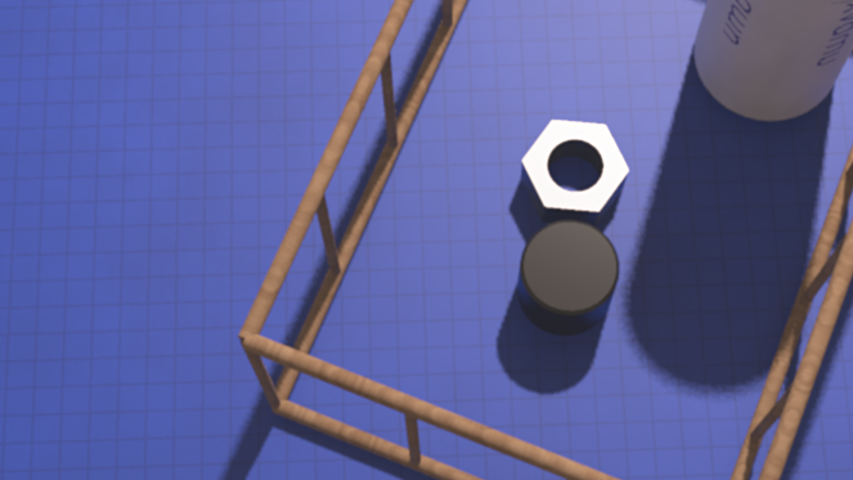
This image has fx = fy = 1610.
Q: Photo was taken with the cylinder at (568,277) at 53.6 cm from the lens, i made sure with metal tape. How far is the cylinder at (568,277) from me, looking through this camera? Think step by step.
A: Distance from the camera = 53.6 cm (as stated)
So the depth is 53.6 cm.
